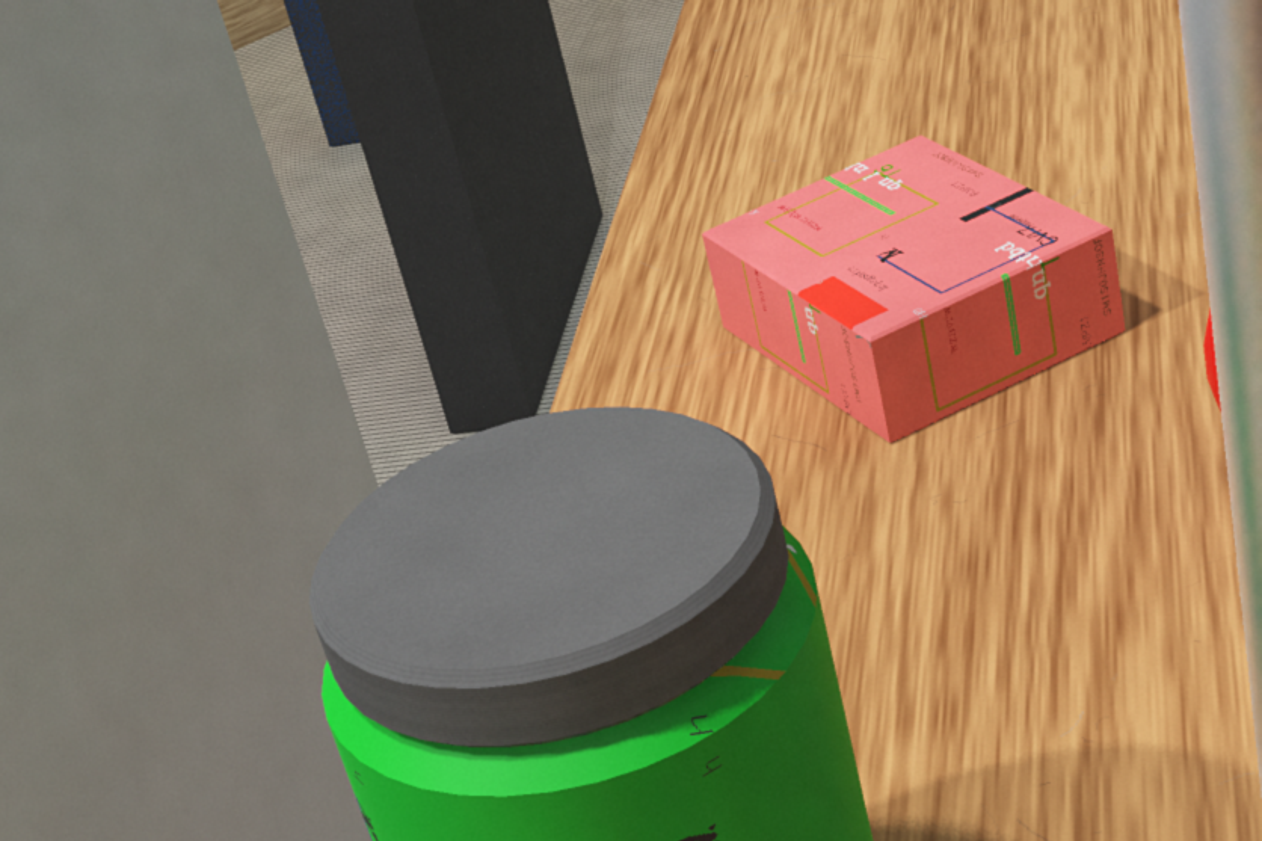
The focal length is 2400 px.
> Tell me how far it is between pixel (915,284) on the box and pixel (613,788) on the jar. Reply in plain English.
Approximately 26.9cm.
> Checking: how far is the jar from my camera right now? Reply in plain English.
It's about 35.8cm away.
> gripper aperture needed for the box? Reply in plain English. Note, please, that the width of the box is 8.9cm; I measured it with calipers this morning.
According to the information above, 8.9cm.
